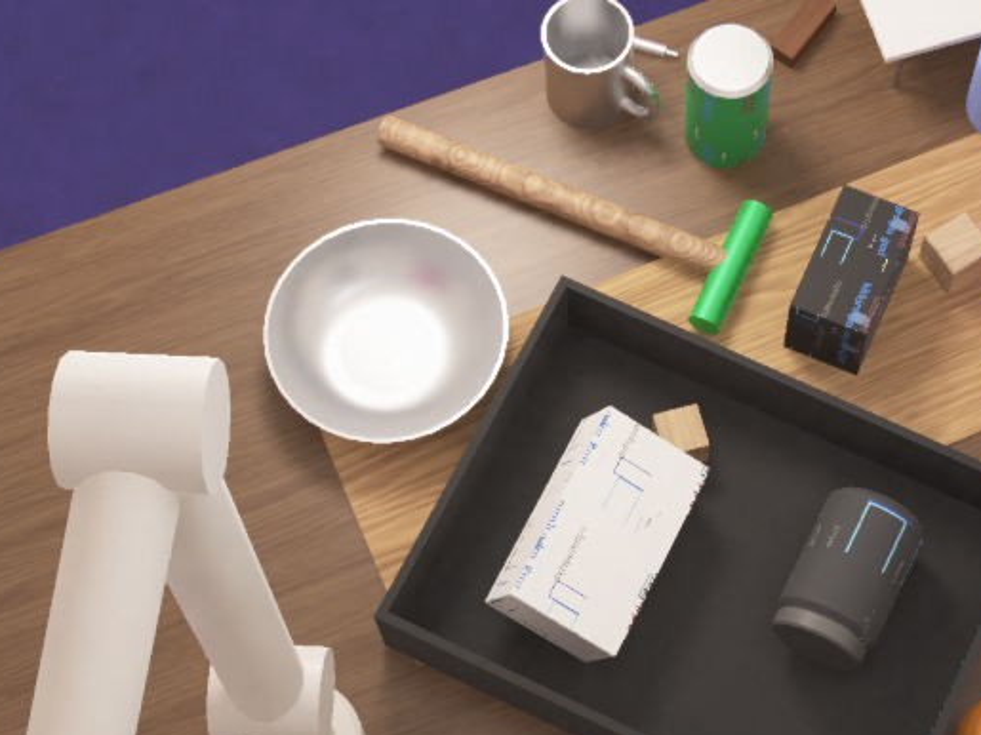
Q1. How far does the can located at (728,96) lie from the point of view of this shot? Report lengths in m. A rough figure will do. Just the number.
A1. 1.7

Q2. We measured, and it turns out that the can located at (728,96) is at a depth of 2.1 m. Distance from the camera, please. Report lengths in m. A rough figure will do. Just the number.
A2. 2.1

